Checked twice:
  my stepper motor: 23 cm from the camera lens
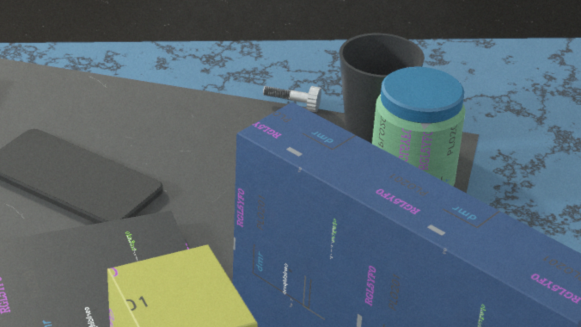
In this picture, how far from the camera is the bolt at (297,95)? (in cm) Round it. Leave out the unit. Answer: 129
